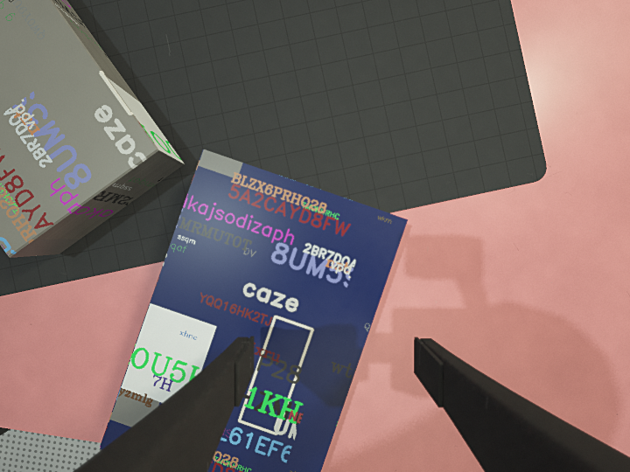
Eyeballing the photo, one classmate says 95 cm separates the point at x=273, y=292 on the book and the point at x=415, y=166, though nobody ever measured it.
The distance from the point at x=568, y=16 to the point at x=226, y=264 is 28 cm.
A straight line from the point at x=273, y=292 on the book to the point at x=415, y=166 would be 12 cm long.
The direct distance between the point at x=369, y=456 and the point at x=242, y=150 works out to 23 cm.
